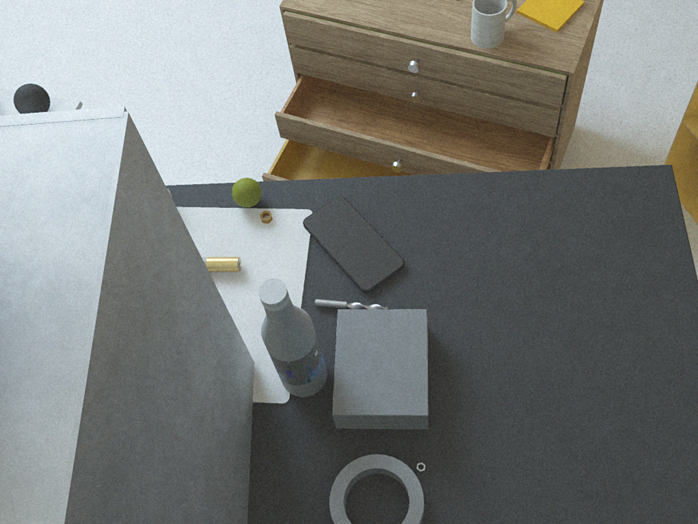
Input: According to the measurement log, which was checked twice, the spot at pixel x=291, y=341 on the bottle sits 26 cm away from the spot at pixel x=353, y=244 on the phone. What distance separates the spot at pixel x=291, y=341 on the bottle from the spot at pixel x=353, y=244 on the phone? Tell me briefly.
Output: 26 cm
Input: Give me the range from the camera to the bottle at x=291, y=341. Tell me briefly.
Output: It's 88 cm away.
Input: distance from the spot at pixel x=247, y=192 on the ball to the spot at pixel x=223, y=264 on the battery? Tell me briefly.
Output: I get 11 cm.
